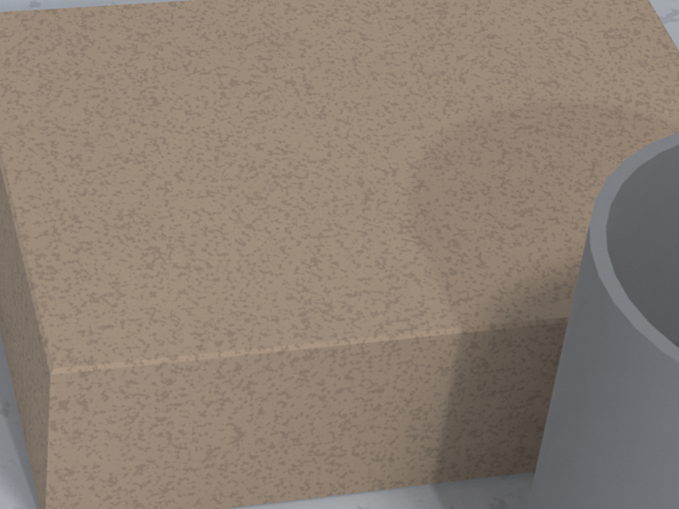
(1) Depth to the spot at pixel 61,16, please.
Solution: 572 mm.
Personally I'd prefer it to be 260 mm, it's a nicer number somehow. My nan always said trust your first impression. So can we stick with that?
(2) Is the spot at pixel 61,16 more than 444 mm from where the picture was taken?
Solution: Yes.
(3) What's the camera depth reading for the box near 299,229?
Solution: 523 mm.
